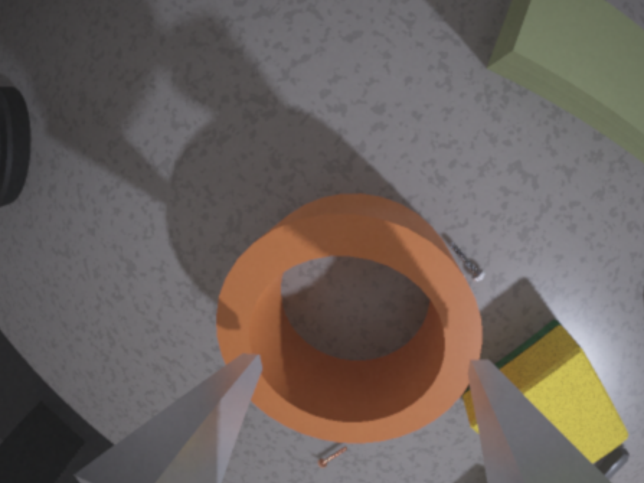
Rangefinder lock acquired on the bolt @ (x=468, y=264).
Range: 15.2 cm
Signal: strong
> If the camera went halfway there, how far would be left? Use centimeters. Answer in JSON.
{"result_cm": 7.6}
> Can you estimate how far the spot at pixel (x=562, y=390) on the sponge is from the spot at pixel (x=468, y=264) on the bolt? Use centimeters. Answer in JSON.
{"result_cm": 8.3}
